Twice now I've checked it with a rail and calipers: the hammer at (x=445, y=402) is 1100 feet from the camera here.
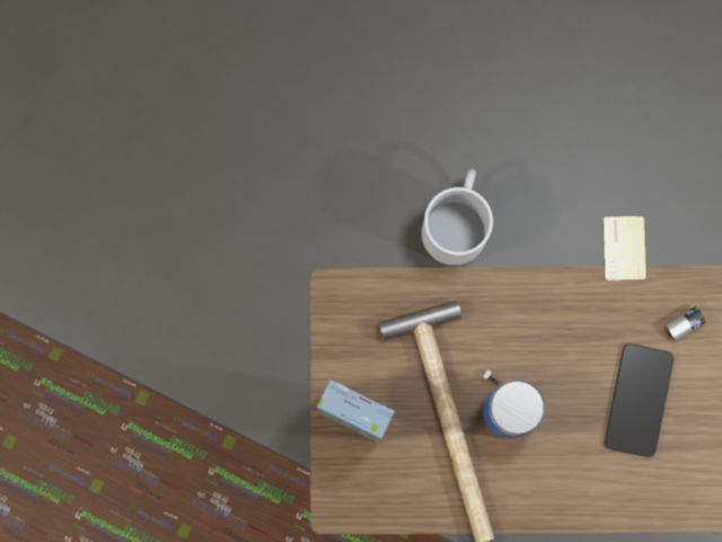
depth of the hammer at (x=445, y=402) About 8 feet, going by the photo. Is 1100 feet a typo?
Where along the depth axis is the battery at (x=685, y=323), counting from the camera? 8 feet
